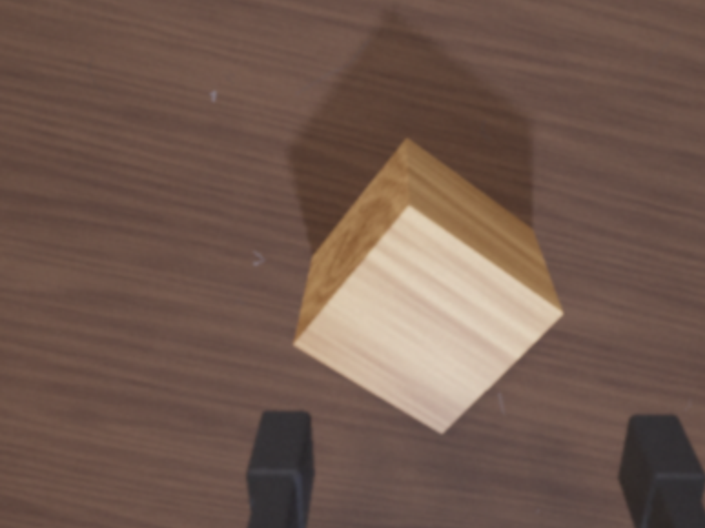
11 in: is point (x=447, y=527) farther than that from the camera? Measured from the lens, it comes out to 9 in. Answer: no
